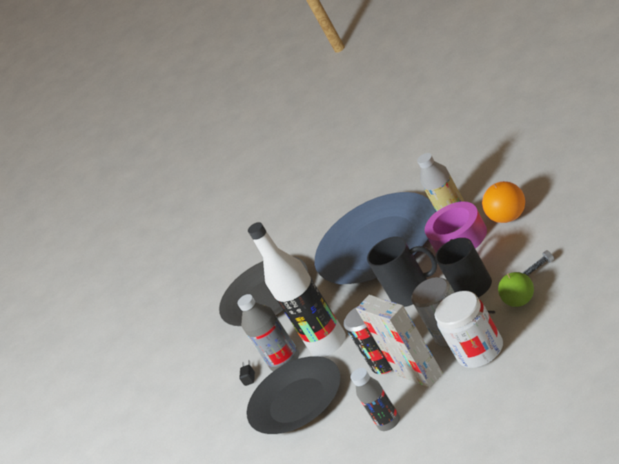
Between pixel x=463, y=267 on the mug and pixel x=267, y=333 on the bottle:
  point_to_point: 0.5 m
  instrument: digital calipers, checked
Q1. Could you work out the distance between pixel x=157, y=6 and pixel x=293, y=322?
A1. 2.4 m

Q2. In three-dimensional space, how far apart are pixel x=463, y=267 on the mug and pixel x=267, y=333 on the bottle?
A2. It comes to 0.5 m.

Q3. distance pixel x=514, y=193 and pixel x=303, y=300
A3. 0.6 m

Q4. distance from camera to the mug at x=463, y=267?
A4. Depth: 3.7 m.

